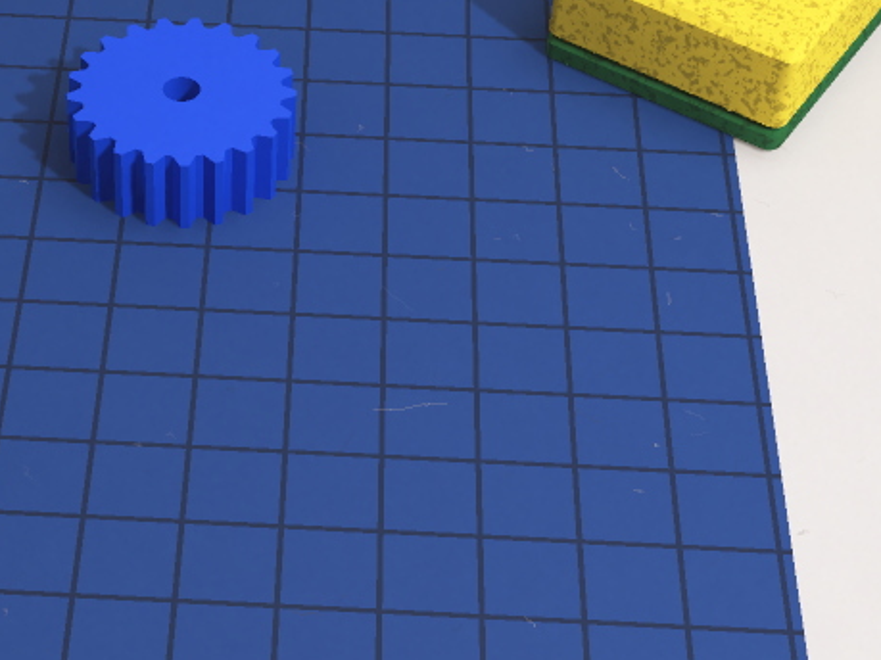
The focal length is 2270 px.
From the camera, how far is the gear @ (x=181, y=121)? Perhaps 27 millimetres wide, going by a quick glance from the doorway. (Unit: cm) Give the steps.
Physical size: about 5.1 cm
Opposite edges: (68, 122), (294, 122)
Size in the image = 294 - 68 = 226 px
Distance from the camera = focal length * physical size / size in the image = 2270 * 5.1 / 226 = 51.2 cm
